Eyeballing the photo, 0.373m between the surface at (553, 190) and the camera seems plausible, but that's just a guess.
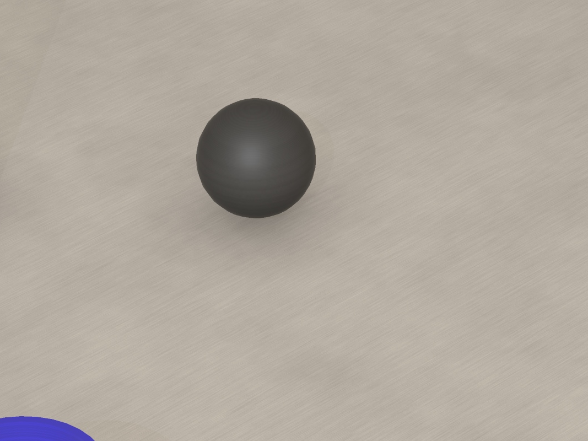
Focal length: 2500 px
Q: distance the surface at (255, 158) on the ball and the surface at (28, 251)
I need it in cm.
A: 11.7
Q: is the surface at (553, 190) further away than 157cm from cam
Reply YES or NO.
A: NO.
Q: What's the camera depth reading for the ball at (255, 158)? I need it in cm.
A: 115.5
